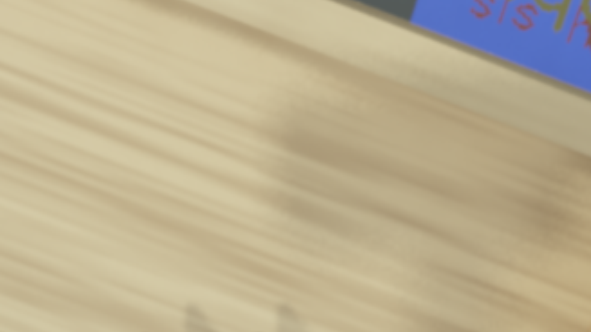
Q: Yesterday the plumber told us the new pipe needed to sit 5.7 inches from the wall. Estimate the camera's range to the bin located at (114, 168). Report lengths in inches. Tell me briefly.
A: About 7.1 inches from the camera.
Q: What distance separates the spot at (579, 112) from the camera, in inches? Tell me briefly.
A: The spot at (579, 112) sits about 5.2 inches away.
